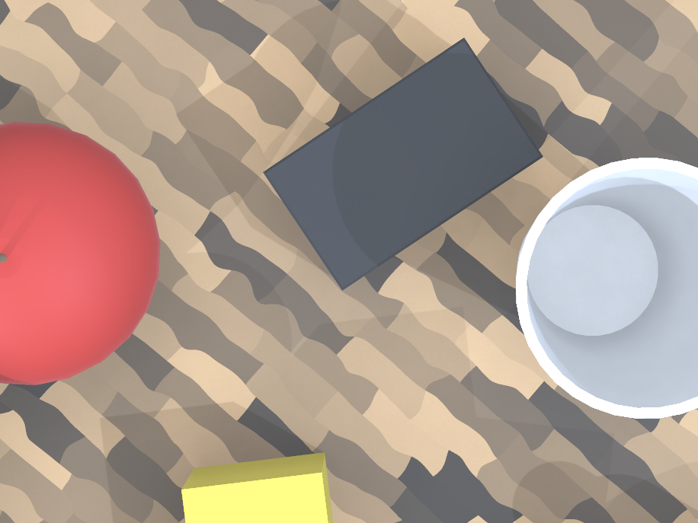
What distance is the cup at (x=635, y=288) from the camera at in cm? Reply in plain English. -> The range from the camera to the cup at (x=635, y=288) is 57.9 centimetres.
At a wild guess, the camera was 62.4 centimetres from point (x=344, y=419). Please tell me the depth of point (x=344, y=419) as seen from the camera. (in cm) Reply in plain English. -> Along the camera's viewing axis, point (x=344, y=419) is 58.5 centimetres out.
